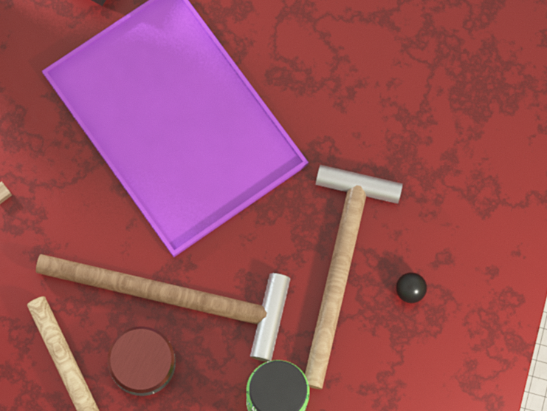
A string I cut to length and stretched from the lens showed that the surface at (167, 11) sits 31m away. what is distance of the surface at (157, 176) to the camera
about 2.09m
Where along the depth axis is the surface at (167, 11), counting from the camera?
31m can't be right. It looks like about 2.15m.
